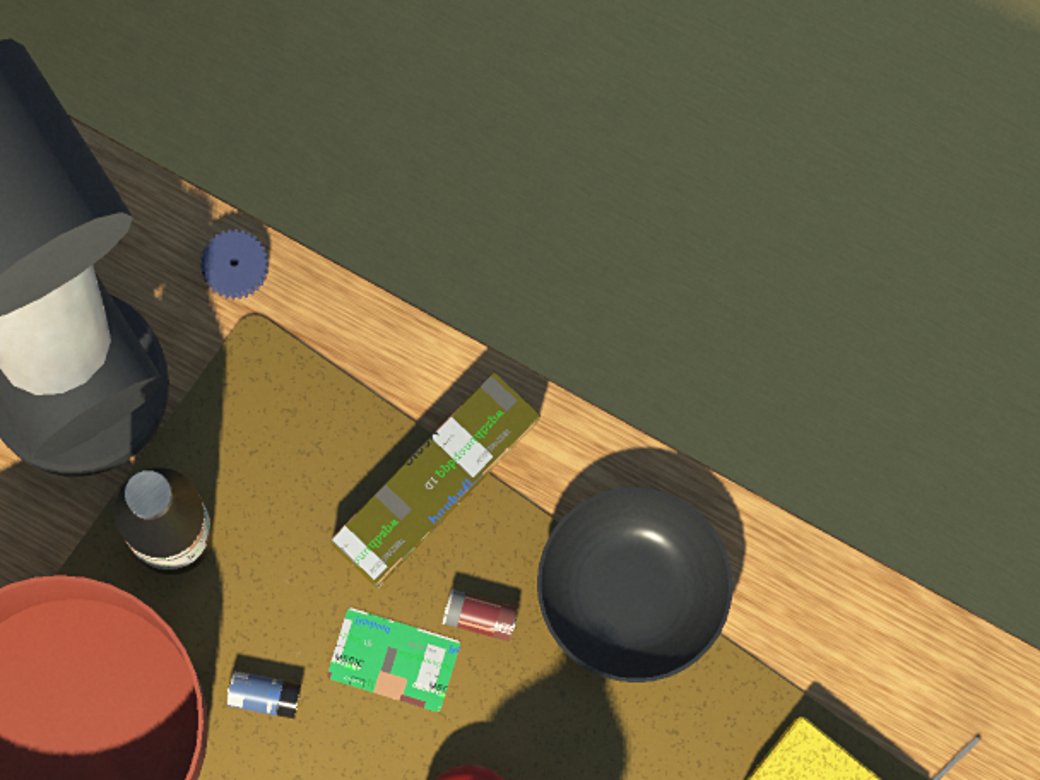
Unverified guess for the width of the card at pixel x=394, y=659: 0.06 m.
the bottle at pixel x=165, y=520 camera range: 1.95 m
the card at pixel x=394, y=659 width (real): 0.05 m
